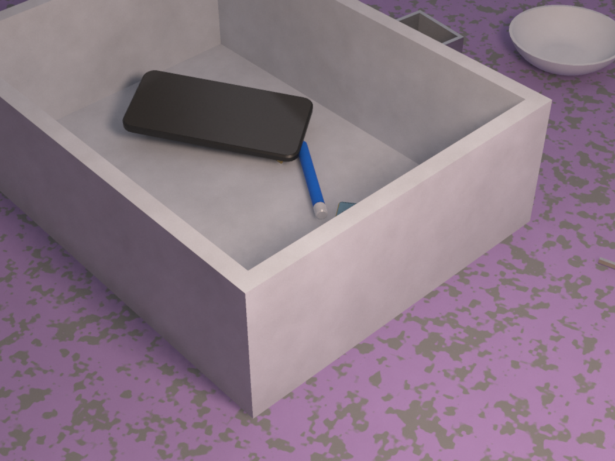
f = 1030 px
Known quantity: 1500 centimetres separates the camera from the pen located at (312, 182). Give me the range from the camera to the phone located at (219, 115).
roughly 91.9 centimetres
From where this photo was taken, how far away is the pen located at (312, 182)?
Roughly 87 centimetres. The 1500 centimetres figure must have the wrong number or unit.
